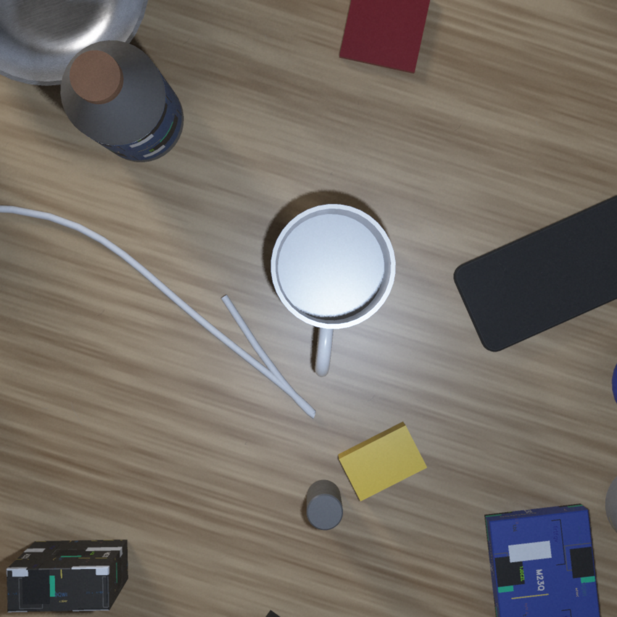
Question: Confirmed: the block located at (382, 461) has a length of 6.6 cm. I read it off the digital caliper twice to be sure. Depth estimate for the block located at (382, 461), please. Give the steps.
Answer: Real size = 6.6 cm (given)
Endpoints: (348, 478), (414, 444)
Size in pixels = √((414 - 348)² + (478 - 444)²) = 74 px
Focal length ≈ 1210 px
Depth = focal length × real size / size in pixels = 1210 × 6.6 / 74 = 107.9 cm
